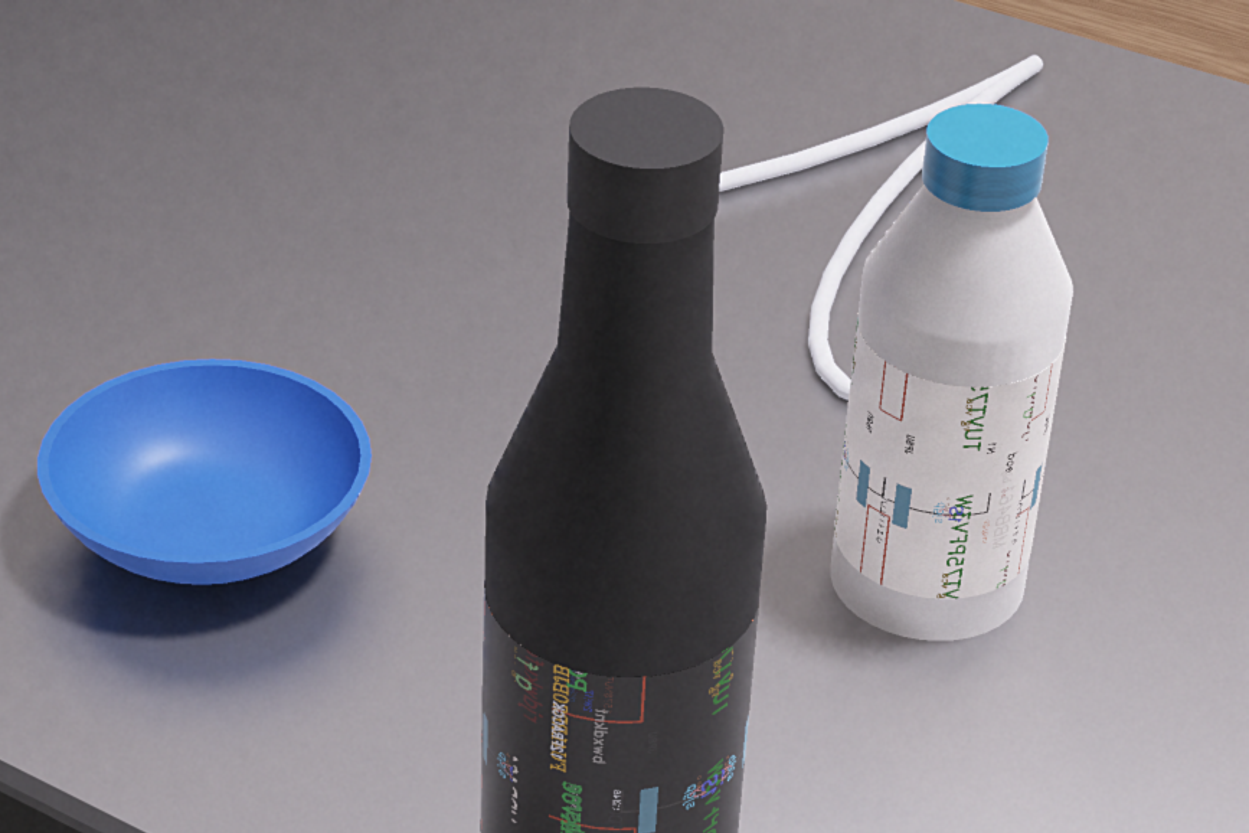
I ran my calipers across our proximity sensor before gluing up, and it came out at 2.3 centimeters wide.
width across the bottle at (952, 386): 5.2 centimeters.
